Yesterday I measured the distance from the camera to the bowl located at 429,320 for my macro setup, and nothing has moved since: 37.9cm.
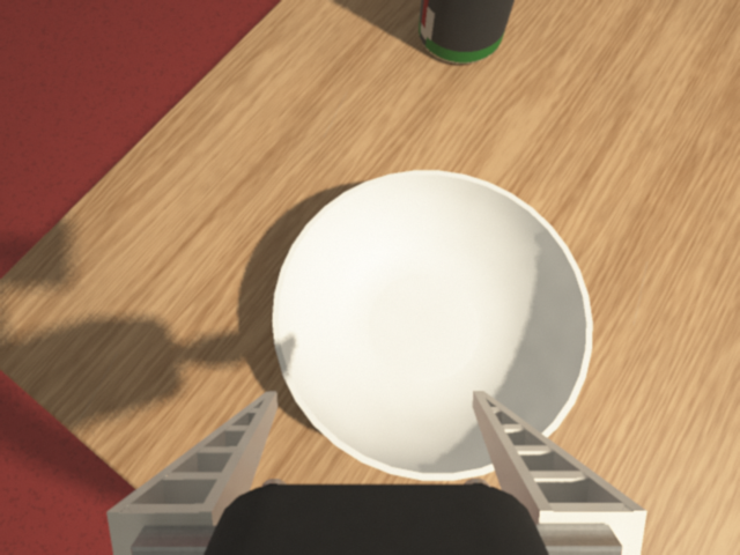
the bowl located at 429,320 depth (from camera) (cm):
37.9
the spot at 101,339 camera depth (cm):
38.3
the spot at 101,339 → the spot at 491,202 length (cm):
33.8
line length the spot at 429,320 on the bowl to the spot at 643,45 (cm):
37.2
